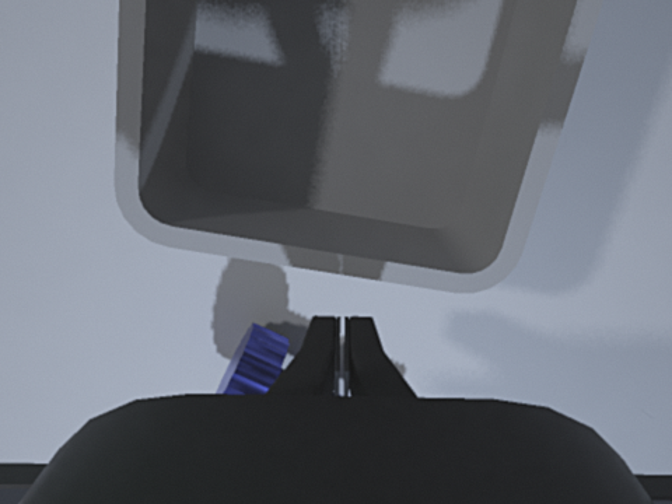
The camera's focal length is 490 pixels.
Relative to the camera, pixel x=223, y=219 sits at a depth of 15.4 centimeters.
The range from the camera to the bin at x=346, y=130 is 17.6 centimeters.
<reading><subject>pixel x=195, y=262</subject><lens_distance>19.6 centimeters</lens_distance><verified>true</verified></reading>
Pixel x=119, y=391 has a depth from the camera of 21.6 centimeters.
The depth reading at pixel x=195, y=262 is 19.6 centimeters.
